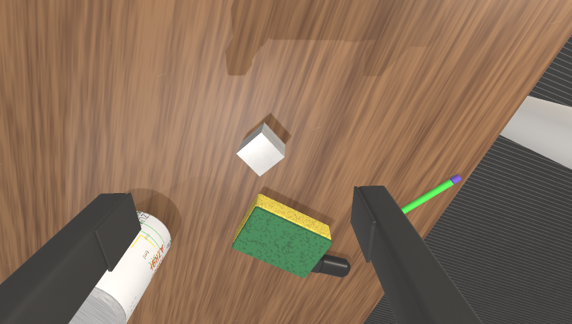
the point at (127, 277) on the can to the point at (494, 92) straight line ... 385mm.
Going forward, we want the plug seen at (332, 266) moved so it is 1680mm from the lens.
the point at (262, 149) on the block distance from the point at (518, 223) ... 1484mm.
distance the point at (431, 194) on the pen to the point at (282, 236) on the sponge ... 169mm.
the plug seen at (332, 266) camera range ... 333mm.
